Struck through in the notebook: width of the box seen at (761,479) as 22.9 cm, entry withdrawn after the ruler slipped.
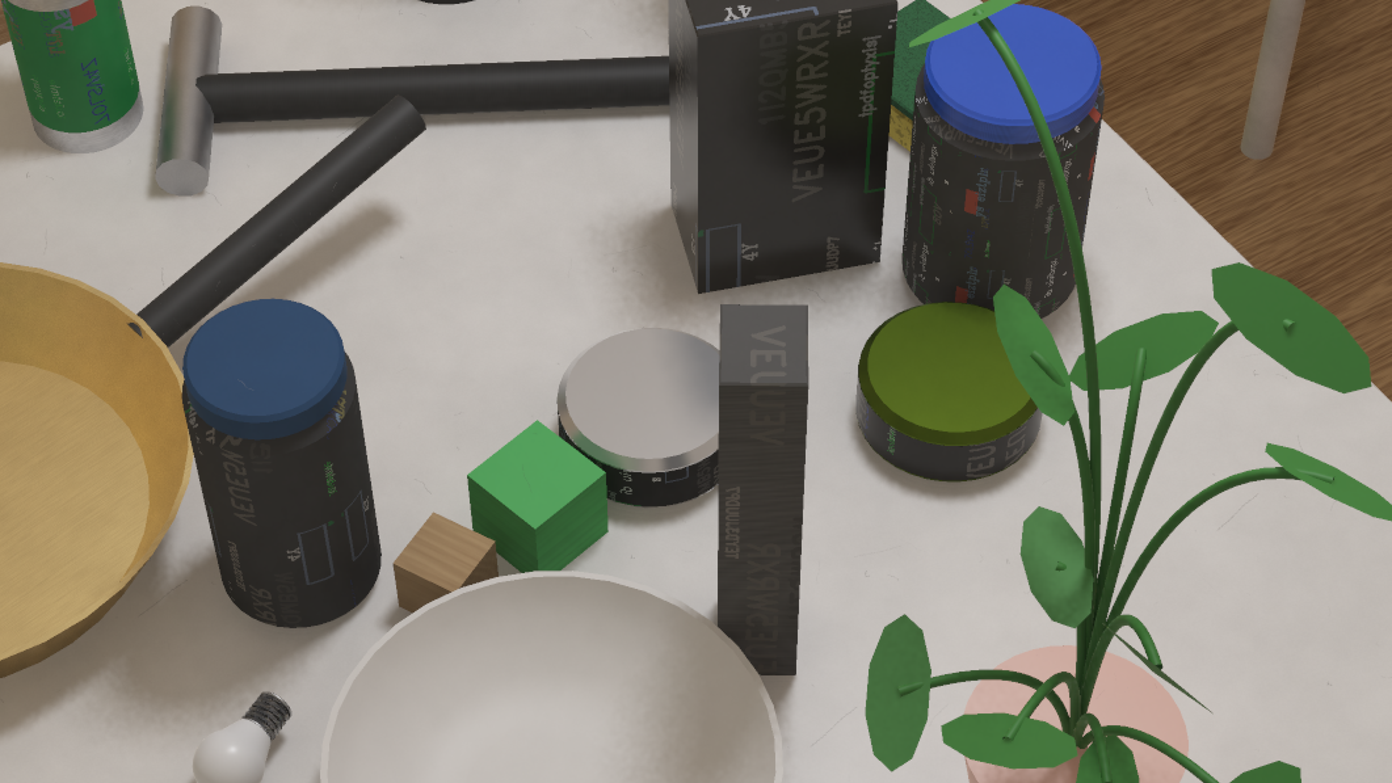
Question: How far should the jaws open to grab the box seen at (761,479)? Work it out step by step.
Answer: Depth ≈ 116.7 cm
Endpoints: (719, 489), (803, 490)
Size in pixels = √((803 − 719)² + (490 − 489)²) = 84 px
Focal length ≈ 2920 px
Physical size = depth × size in pixels ÷ focal length = 116.7 × 84 ÷ 2920 = 3.4 cm
